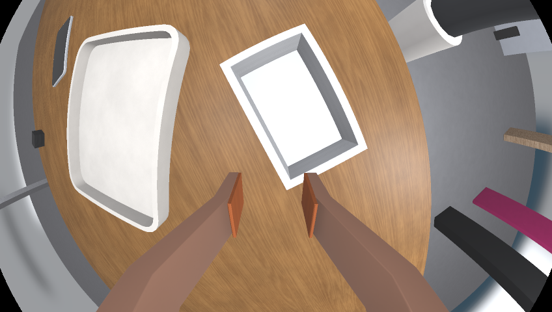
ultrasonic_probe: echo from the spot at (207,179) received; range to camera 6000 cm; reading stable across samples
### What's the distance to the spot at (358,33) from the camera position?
16.4 cm.

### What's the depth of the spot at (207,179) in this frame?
It looks closer to 20 cm, so I'd double-check that 6000 cm.

